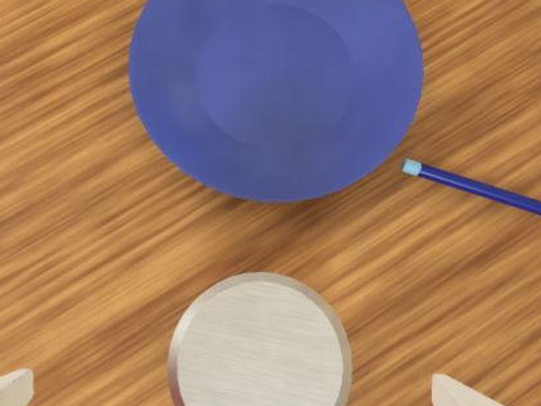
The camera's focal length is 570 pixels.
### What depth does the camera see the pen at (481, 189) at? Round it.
approximately 34 cm

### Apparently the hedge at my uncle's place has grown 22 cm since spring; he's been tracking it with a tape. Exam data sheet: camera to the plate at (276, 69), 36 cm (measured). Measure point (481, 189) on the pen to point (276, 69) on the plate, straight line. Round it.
approximately 15 cm

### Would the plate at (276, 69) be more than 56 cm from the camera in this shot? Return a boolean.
false

